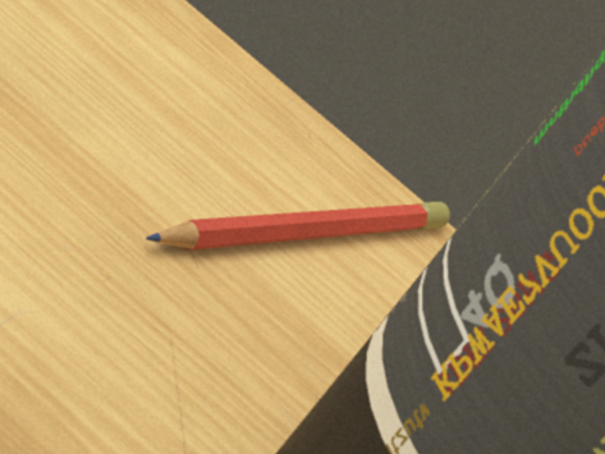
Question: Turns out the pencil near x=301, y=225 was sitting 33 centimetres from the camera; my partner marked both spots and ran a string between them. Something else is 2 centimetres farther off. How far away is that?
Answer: 35 centimetres

